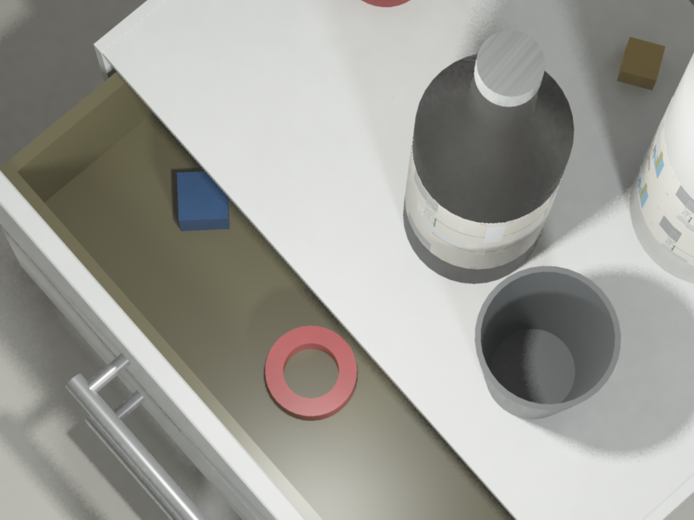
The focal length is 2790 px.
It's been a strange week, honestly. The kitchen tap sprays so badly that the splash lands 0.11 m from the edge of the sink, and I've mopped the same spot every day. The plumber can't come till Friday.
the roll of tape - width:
0.05 m
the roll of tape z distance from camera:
1.6 m
